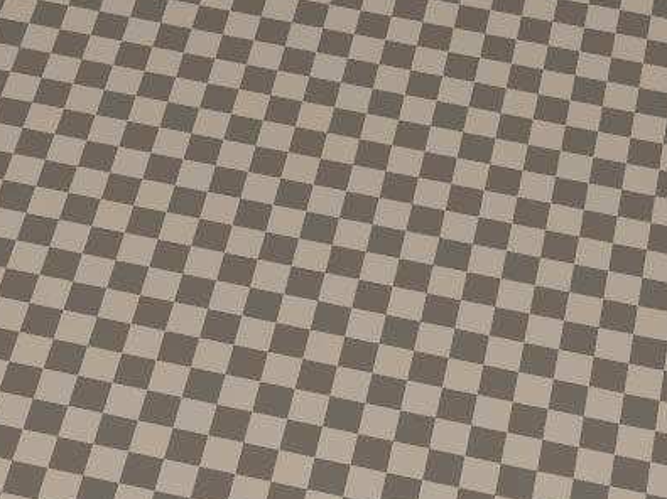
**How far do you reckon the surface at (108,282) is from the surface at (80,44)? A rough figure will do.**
10 centimetres

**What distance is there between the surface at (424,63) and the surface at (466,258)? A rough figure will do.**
8 centimetres

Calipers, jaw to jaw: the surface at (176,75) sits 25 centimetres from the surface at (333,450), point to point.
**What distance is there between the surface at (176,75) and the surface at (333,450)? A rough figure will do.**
25 centimetres

